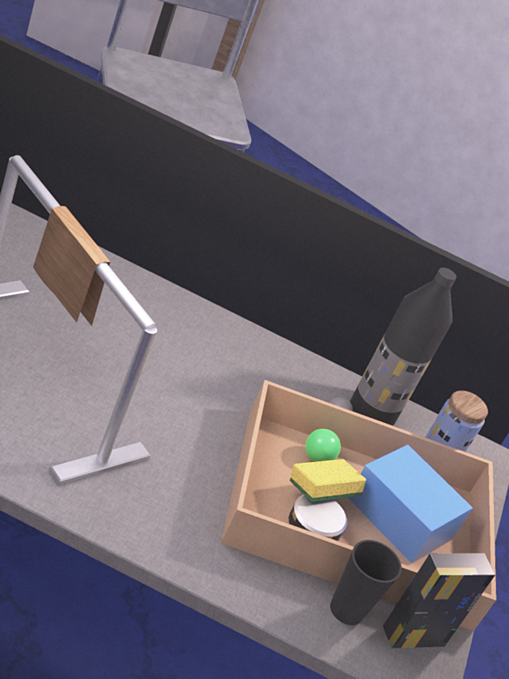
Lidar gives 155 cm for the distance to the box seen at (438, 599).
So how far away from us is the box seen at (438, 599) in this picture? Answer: 155 cm
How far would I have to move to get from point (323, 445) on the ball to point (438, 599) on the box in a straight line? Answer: Approximately 32 cm
